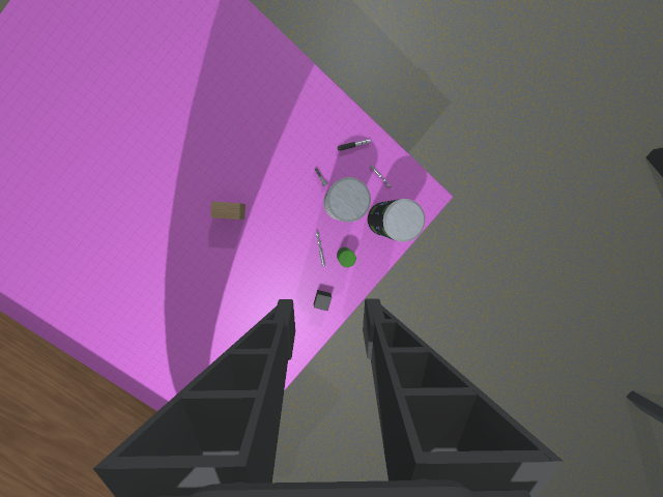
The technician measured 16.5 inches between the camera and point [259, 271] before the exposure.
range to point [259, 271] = 16.5 inches
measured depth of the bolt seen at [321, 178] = 15.8 inches
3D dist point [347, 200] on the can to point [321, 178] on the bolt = 4.1 inches
